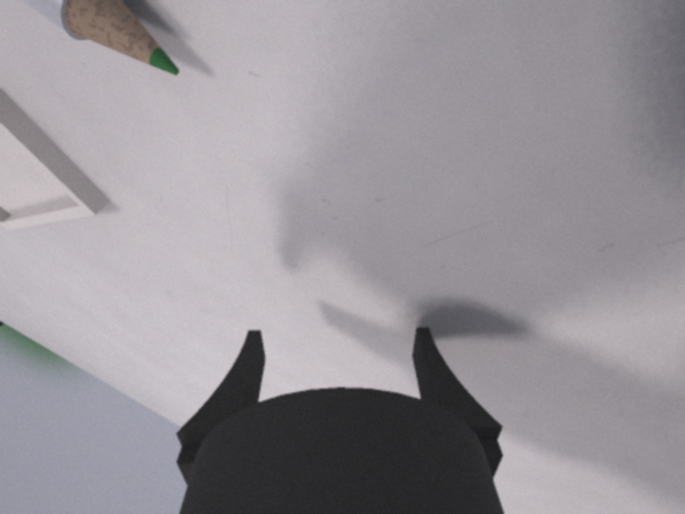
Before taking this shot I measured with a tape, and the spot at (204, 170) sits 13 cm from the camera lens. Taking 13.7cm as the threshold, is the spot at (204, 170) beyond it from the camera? No
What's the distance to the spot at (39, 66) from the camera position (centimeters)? Around 12.6cm
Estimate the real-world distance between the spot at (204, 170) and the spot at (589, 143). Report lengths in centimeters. Around 11cm
